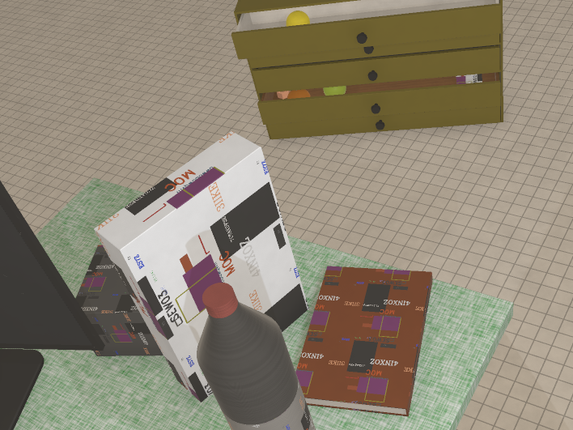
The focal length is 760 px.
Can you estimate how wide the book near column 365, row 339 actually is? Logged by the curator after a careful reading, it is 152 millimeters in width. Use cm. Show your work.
Actual span = 15.2 cm, as given
Answer: 15.2 cm
